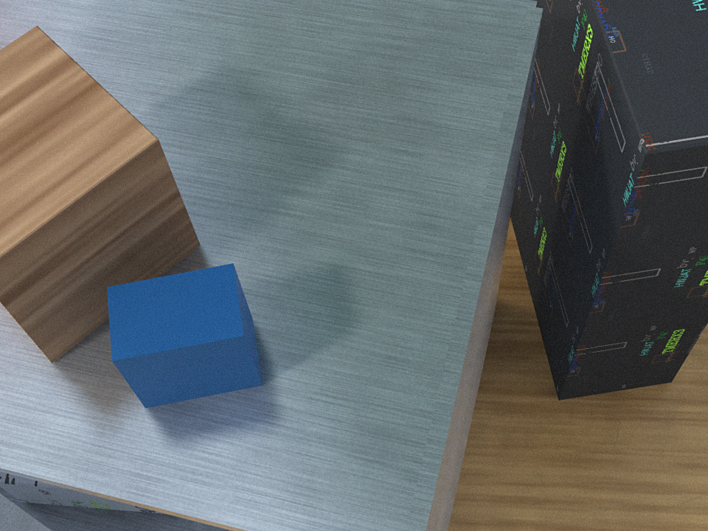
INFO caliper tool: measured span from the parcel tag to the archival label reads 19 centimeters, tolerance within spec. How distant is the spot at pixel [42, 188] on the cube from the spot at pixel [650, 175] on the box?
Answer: 20.2 centimeters
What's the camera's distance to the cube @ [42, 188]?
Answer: 25.3 centimeters
